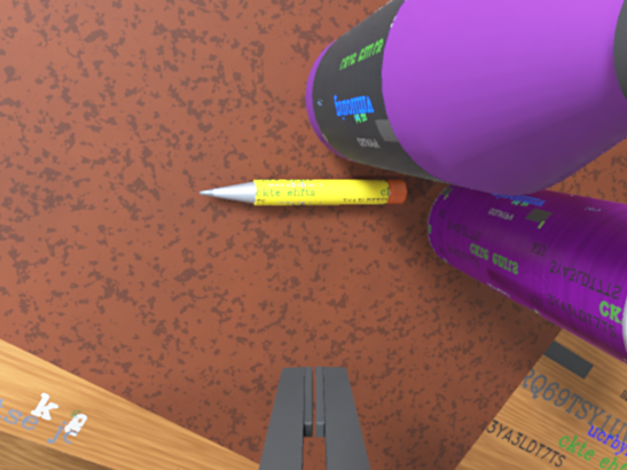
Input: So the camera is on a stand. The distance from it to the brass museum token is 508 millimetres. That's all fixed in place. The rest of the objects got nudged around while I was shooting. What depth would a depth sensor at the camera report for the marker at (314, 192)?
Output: Approximately 222 millimetres.
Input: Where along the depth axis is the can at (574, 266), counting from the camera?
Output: Approximately 150 millimetres.
